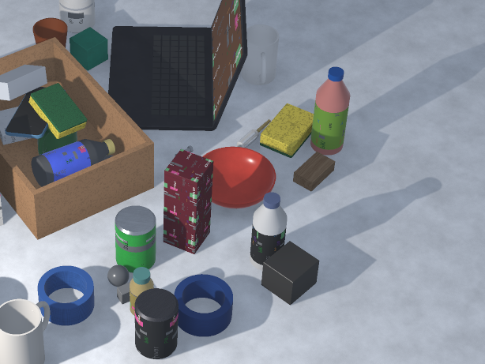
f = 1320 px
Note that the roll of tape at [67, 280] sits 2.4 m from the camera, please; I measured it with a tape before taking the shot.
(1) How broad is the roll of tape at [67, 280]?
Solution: 0.1 m.
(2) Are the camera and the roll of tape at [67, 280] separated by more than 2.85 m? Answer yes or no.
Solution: No.
